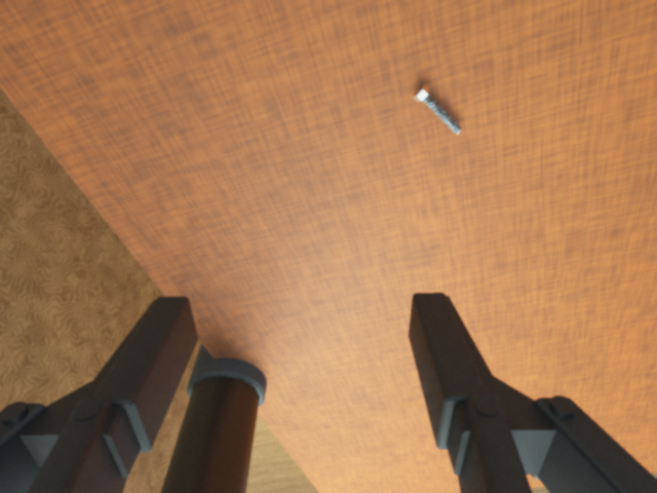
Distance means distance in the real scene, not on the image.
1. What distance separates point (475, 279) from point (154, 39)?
32.1 cm
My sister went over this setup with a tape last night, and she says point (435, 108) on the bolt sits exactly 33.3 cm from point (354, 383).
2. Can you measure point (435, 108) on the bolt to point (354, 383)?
33.3 cm
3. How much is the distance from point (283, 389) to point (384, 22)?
40.3 cm
